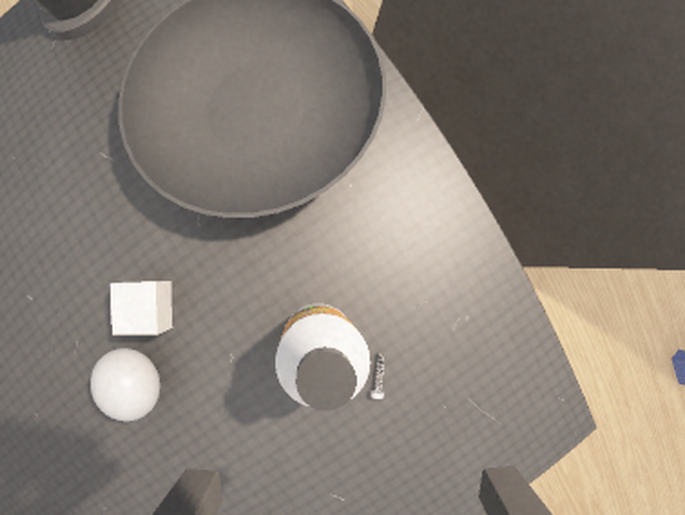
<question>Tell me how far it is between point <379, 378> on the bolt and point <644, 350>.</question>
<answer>Around 143.6 centimeters.</answer>
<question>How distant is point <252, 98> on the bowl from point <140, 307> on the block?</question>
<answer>Around 18.5 centimeters.</answer>
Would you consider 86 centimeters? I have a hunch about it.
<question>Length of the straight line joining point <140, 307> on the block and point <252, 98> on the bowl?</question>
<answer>Around 18.5 centimeters.</answer>
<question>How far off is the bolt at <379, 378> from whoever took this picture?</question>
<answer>Around 32 centimeters.</answer>
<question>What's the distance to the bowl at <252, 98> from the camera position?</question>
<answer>Around 32.2 centimeters.</answer>
